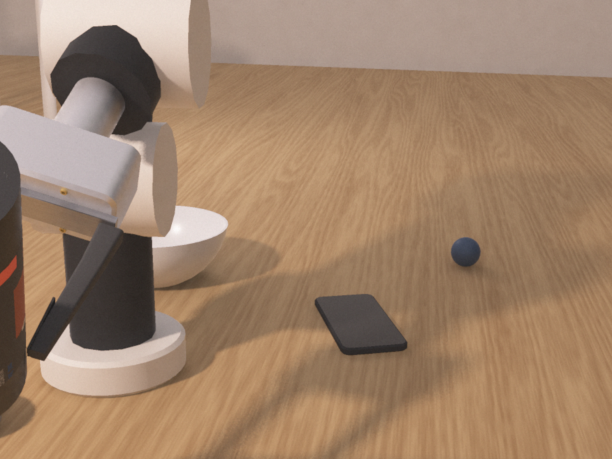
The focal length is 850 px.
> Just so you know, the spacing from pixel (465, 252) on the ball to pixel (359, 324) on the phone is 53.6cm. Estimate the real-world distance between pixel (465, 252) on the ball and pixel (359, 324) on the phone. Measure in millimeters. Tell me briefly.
536 mm
